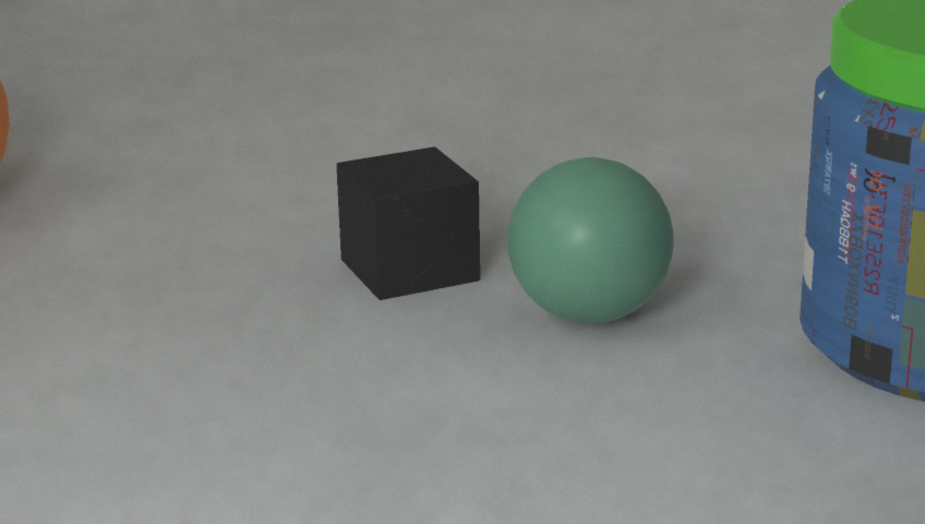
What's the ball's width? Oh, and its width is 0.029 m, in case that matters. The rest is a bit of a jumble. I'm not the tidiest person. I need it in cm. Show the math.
Actual size = 2.9 cm (given)
There's nothing to calculate: the width is 2.9 cm.
